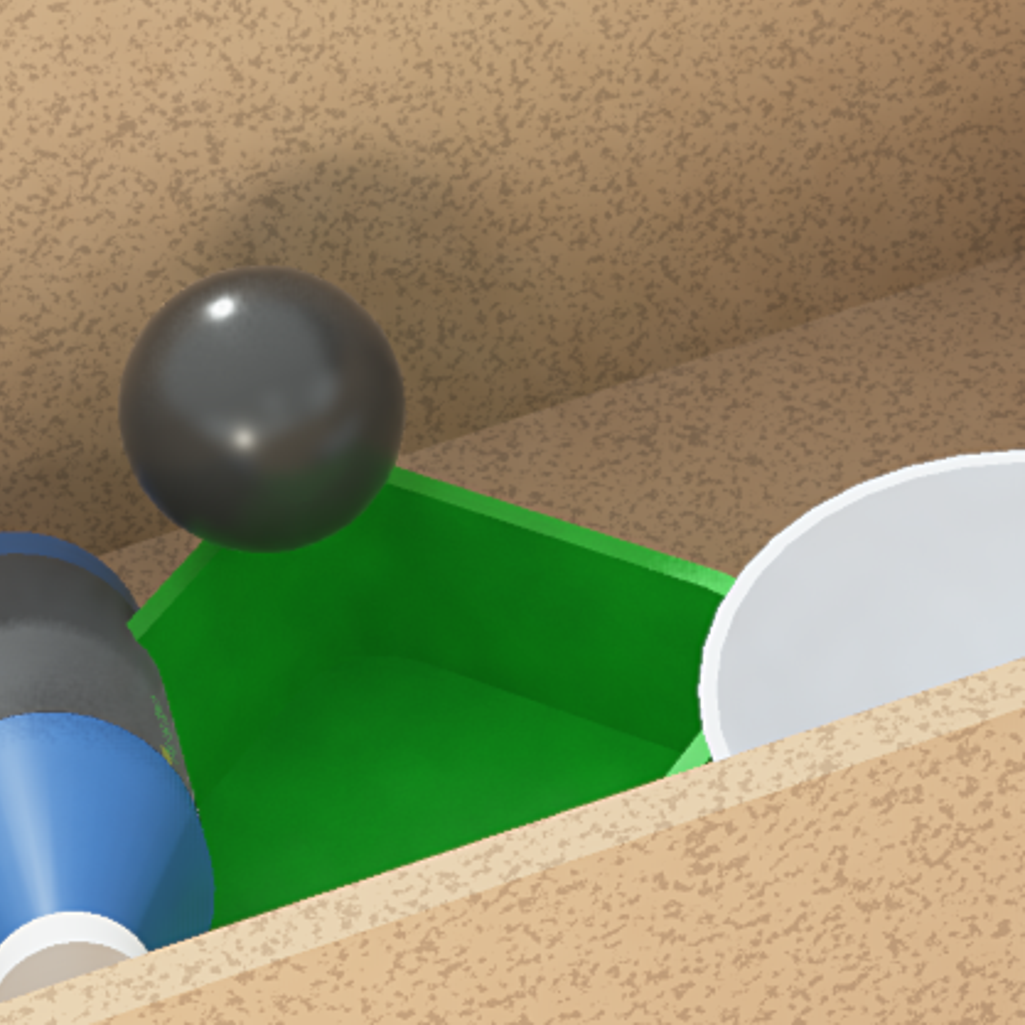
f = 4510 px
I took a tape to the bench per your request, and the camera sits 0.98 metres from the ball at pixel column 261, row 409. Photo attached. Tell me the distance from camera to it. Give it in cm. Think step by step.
Distance = 98.0 cm (your figure)
Answer: 98.0 cm
